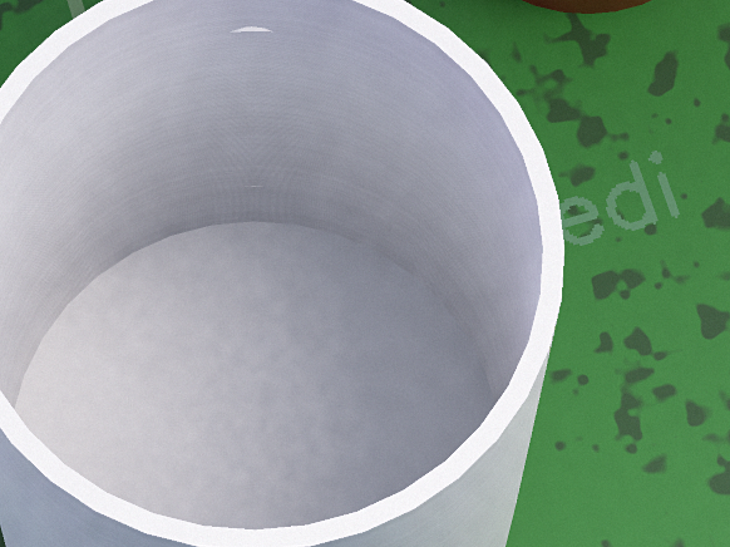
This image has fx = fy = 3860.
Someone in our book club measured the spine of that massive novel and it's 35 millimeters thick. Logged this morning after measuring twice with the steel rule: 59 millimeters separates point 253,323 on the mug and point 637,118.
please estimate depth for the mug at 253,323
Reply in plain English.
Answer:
It's 500 millimeters away.
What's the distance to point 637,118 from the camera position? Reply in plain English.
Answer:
It's 514 millimeters away.
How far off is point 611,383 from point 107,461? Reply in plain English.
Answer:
I get 66 millimeters.
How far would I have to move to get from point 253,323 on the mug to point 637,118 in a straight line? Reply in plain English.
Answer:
Straight line: 59 millimeters.
